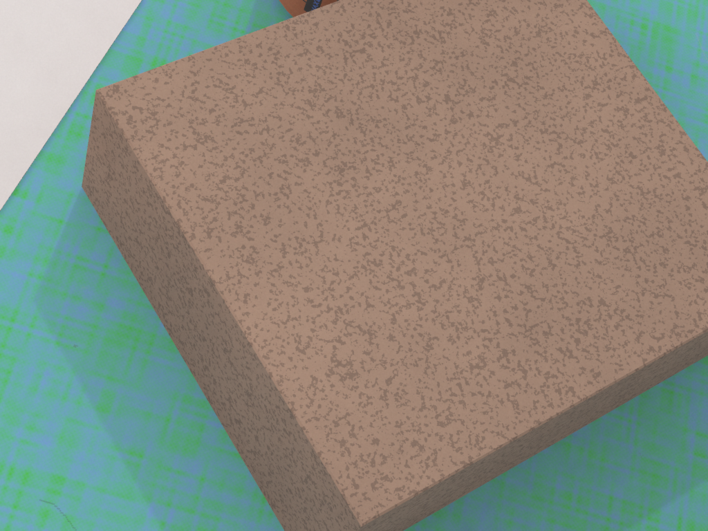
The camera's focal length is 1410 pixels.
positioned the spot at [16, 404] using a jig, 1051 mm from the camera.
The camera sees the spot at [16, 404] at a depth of 1051 mm.
